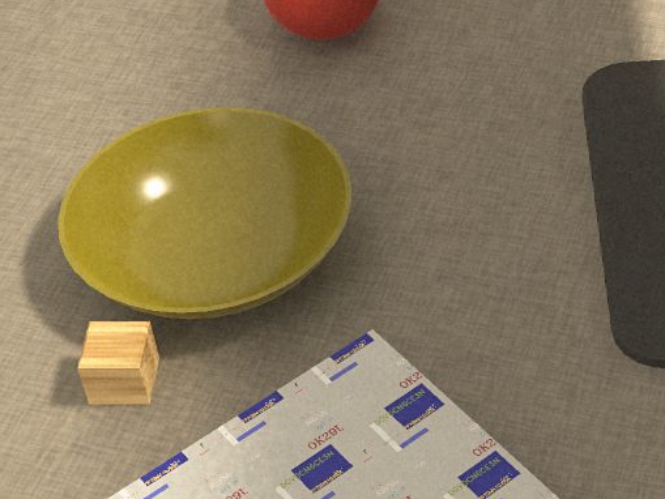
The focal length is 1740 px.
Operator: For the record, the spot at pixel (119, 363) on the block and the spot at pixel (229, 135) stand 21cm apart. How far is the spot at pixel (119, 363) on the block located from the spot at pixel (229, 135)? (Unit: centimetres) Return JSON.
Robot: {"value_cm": 21}
